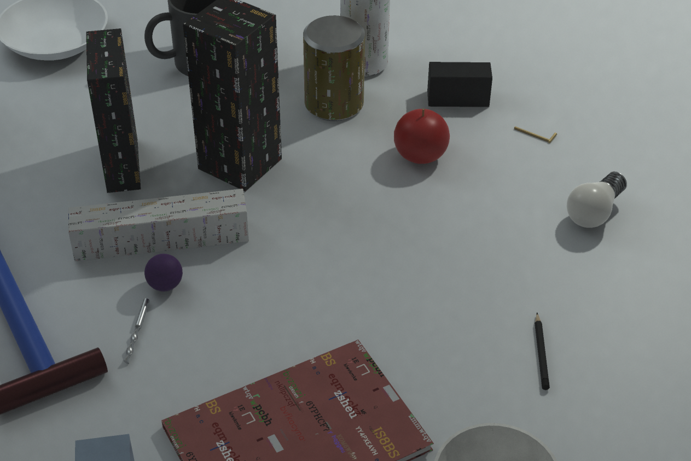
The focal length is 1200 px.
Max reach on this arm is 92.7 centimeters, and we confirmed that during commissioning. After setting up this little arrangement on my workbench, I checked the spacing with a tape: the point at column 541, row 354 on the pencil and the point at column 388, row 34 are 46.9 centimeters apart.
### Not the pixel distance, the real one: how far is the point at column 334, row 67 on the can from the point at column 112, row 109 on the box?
About 25.1 centimeters

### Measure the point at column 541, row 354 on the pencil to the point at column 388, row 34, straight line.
46.9 centimeters

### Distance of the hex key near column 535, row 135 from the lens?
About 134.1 centimeters

